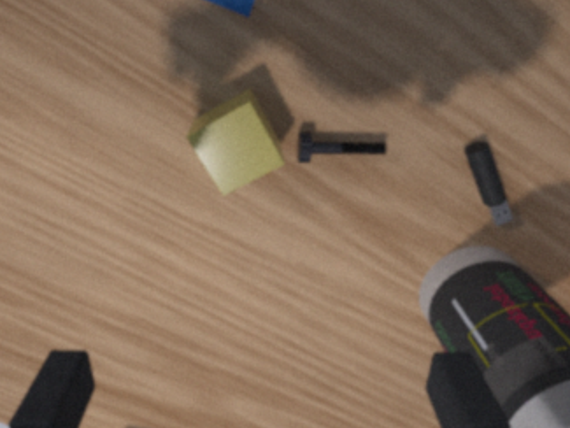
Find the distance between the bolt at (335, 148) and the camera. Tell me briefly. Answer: About 21 centimetres.
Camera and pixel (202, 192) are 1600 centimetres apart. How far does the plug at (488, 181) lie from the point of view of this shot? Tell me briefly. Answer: I'd estimate 22 centimetres.
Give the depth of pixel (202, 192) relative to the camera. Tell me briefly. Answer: Roughly 22 centimetres. The 1600 centimetres figure must have the wrong number or unit.
